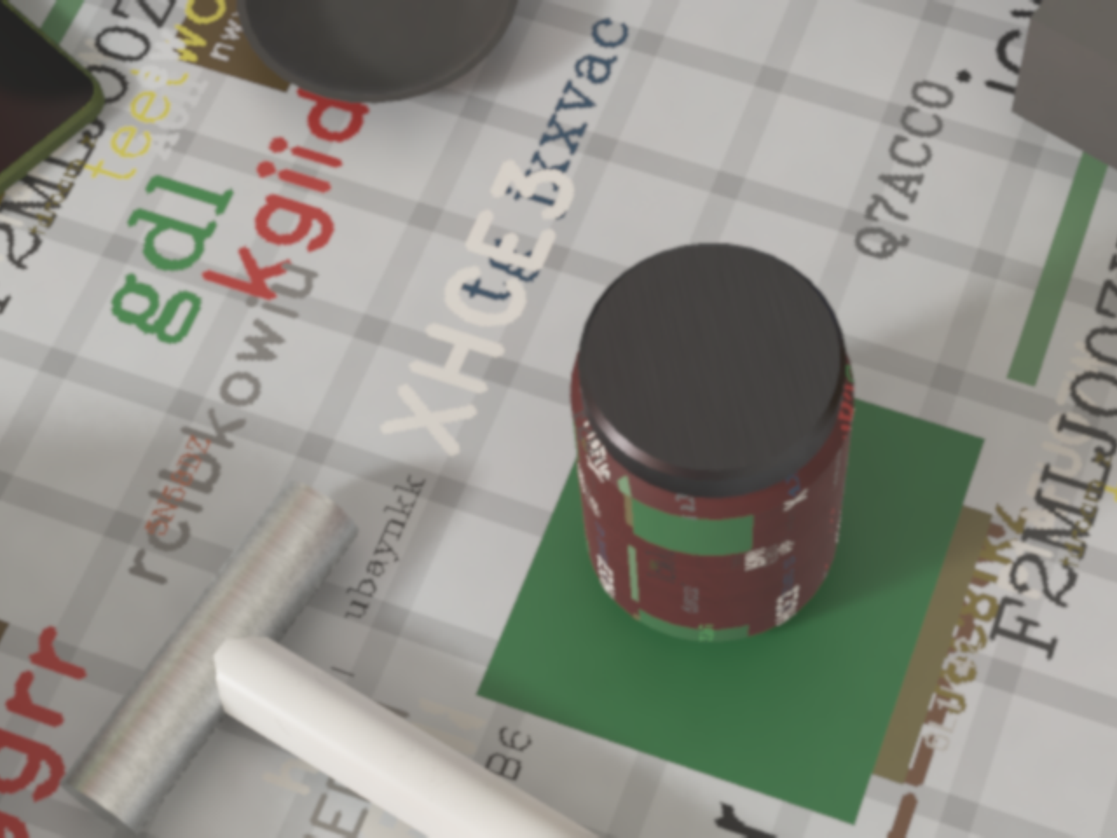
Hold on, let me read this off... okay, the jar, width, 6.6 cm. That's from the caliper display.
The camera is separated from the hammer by 60.3 cm.
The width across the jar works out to 6.6 cm.
